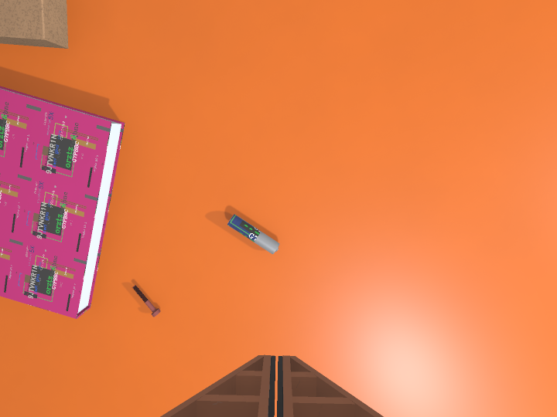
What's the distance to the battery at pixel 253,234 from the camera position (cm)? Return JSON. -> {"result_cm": 27.5}
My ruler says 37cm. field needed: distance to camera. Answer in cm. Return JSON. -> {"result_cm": 37}
